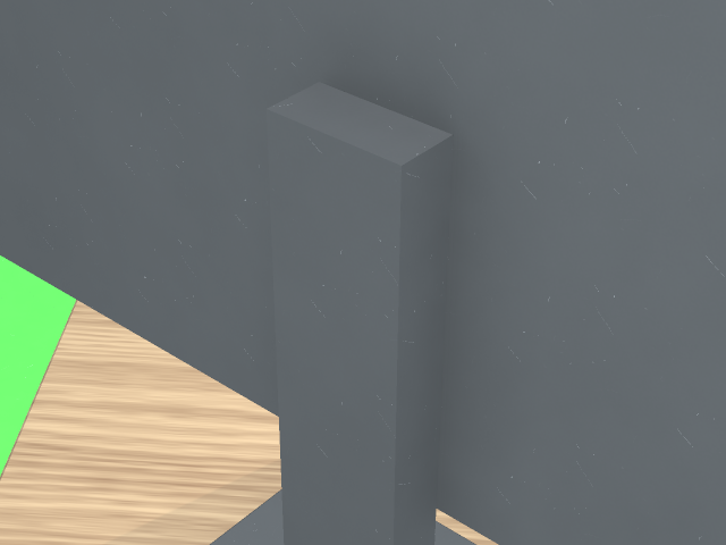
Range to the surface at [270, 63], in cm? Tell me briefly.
The surface at [270, 63] sits about 46.9 centimetres away.

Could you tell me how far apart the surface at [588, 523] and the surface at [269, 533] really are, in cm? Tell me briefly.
23.4 centimetres or so.

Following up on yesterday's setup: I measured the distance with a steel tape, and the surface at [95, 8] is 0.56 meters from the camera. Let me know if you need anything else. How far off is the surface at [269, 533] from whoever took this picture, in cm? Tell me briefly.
The camera is 71.1 centimetres from the surface at [269, 533].

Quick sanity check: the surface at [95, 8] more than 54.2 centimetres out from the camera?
yes

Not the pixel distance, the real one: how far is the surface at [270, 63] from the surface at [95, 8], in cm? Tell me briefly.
I get 9.7 centimetres.

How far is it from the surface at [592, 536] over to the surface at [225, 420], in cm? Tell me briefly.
I get 34 centimetres.

